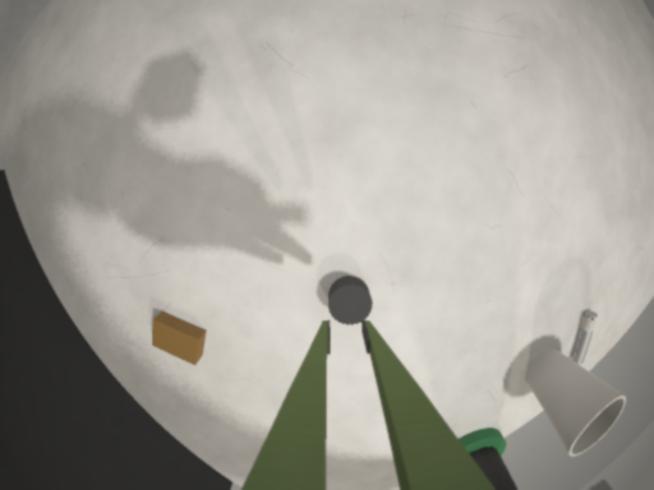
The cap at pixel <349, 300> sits 20 centimetres from the camera.
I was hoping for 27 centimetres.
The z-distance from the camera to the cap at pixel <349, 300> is 20 centimetres.
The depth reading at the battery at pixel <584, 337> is 21.6 centimetres.
